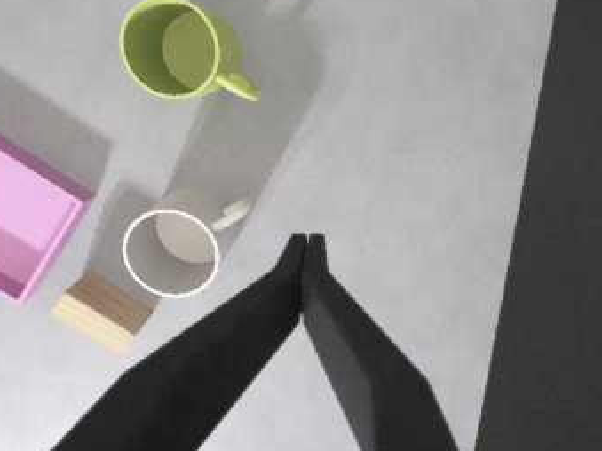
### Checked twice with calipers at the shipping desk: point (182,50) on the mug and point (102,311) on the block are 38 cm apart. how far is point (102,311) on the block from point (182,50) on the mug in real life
38 cm, as you mentioned.

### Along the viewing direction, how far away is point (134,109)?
63.2 cm from the camera.

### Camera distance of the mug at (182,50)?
59.4 cm.

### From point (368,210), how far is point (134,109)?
35.8 cm

